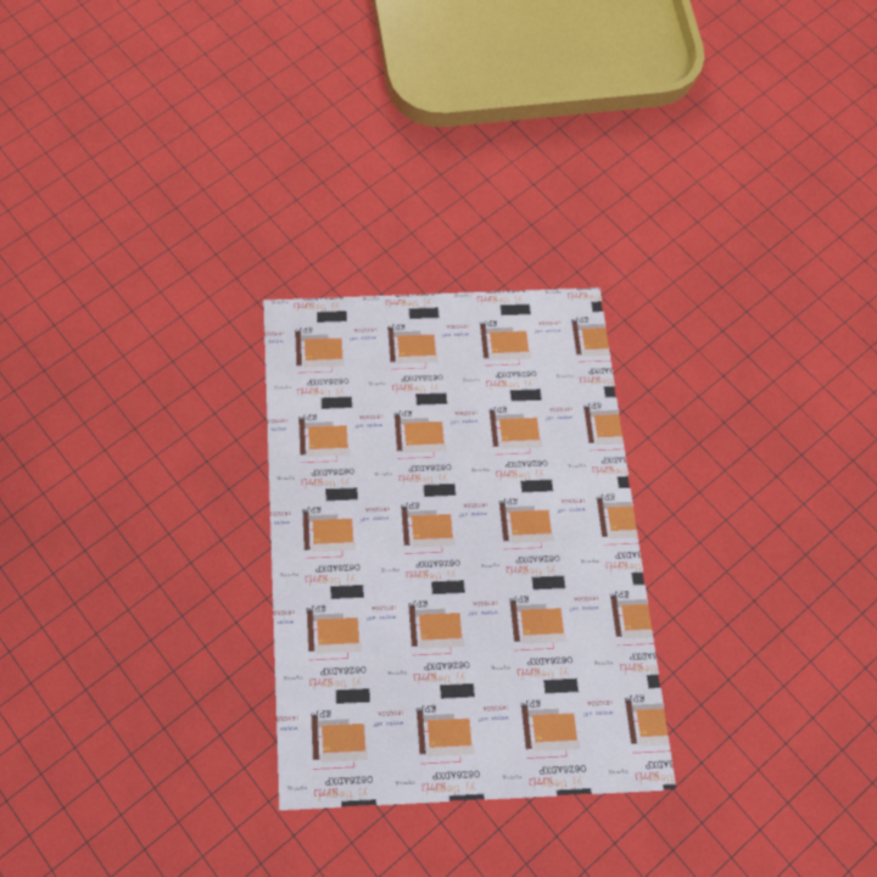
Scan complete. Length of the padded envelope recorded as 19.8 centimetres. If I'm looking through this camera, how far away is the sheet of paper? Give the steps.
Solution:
Actual span ≈ 29.6 cm
Edges: (458, 294), (477, 799)
Span in pixels = sqrt((477 - 458)^2 + (799 - 294)^2) = 505 px
Focal length ≈ 1020 px
Depth = focal length * actual span / span in pixels = 1020 * 29.6 / 505 = 59.8 cm
